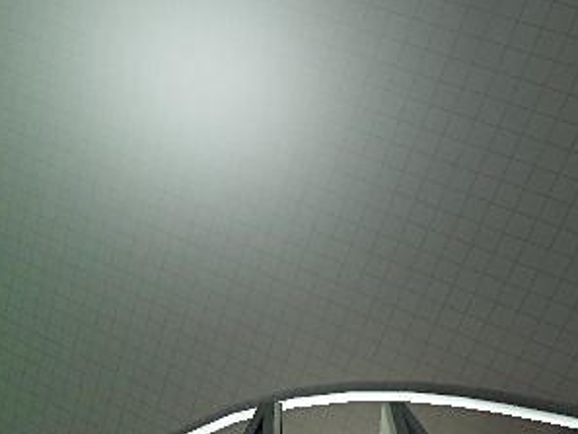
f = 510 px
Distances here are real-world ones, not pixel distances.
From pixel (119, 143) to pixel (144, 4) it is 0.059 m.
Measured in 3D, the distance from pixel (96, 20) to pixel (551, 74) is 0.189 m.
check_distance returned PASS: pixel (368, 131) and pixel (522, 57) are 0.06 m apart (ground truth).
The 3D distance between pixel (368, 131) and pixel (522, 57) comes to 0.06 m.
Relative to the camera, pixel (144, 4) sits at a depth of 0.234 m.
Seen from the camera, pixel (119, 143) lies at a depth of 0.244 m.
